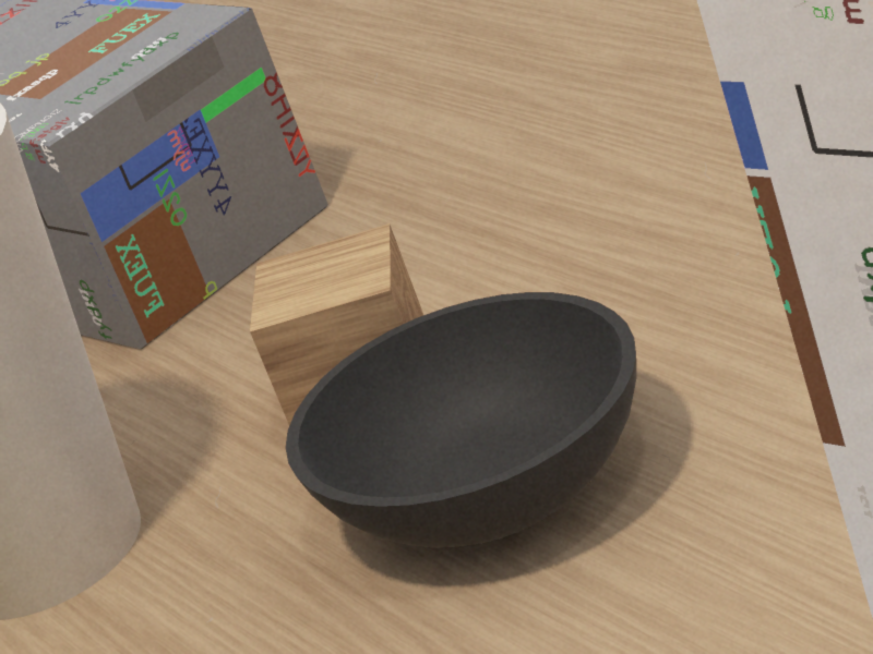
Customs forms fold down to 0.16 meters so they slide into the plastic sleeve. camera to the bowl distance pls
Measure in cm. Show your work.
True span ≈ 7.6 cm
Edge pixels: (303, 484), (635, 363)
Apparent span = √((635 − 303)² + (484 − 363)²) = 353 px
Focal length ≈ 2270 px
Depth = focal length × true span / apparent span = 2270 × 7.6 / 353 = 48.9 cm
